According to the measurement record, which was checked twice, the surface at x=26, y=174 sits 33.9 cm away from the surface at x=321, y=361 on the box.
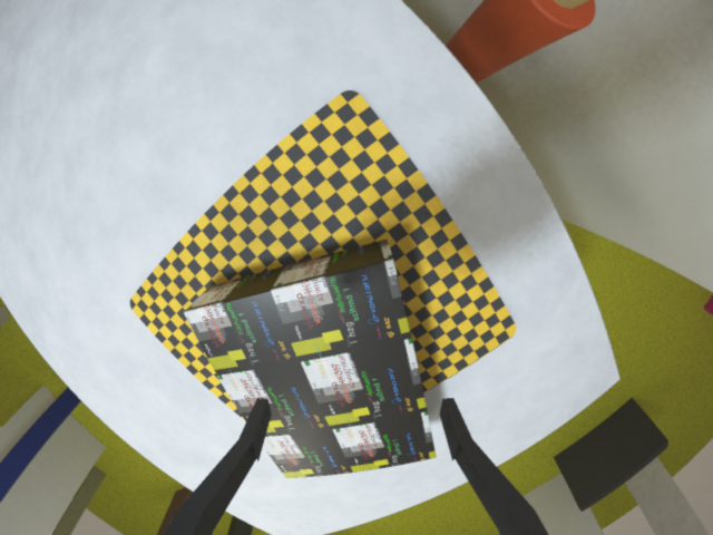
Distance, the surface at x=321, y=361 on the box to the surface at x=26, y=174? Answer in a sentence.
The straight-line distance between the surface at x=321, y=361 on the box and the surface at x=26, y=174 is 33.9 cm.
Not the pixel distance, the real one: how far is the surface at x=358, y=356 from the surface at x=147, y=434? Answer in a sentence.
The surface at x=358, y=356 and the surface at x=147, y=434 are 30.6 cm apart.
